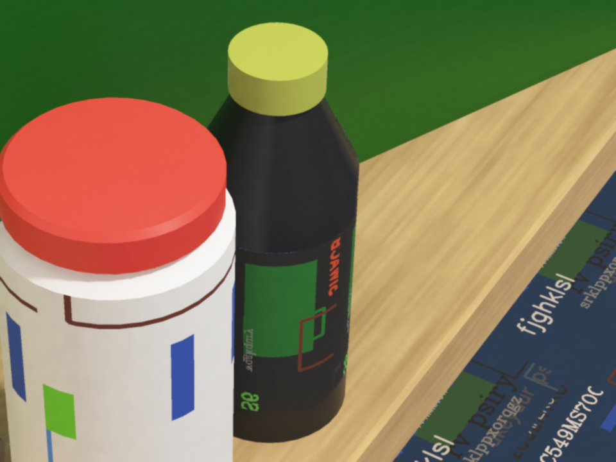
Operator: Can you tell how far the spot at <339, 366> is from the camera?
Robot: ~0.68m
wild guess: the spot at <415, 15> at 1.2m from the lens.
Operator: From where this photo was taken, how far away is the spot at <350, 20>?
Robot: ~0.75m
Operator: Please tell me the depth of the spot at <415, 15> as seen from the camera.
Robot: ~0.77m
